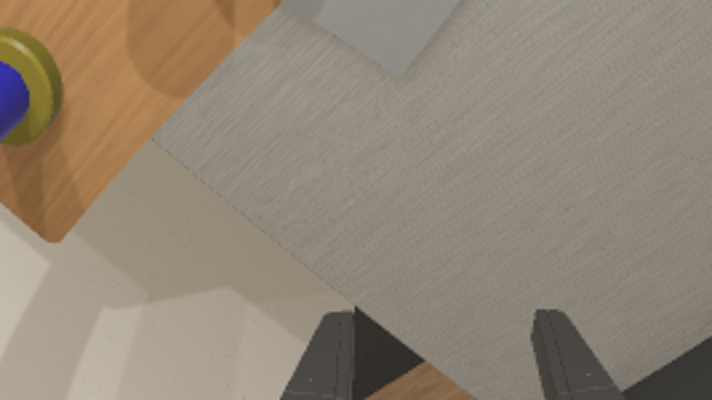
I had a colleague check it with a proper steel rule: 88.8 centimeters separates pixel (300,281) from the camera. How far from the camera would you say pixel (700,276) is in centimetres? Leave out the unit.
40
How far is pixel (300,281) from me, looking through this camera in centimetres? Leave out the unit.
88.8
